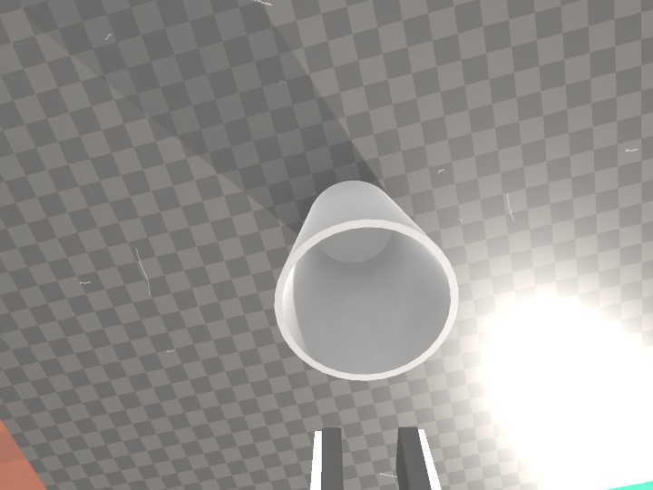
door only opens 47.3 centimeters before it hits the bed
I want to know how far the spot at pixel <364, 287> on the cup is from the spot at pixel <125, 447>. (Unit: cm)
20.5 centimeters

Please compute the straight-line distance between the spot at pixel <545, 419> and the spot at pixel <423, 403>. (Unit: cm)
8.2 centimeters

